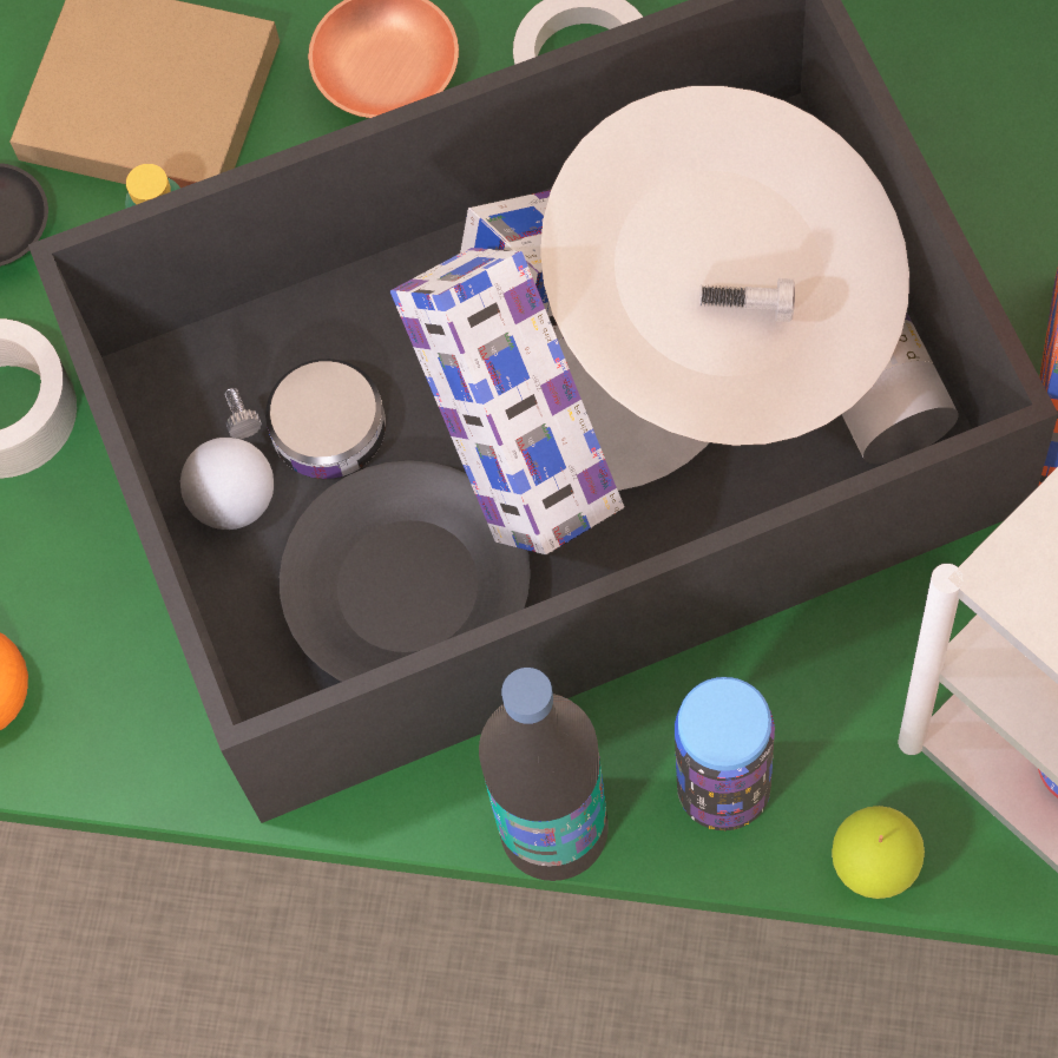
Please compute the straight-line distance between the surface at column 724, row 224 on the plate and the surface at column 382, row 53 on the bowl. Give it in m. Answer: 0.37
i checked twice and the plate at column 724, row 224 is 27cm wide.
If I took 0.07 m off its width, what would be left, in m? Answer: 0.2
